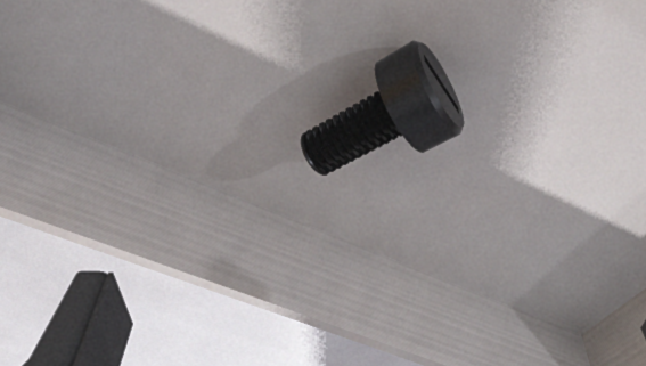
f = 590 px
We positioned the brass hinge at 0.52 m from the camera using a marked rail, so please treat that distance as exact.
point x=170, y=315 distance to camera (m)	0.29
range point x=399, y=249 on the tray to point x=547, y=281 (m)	0.06
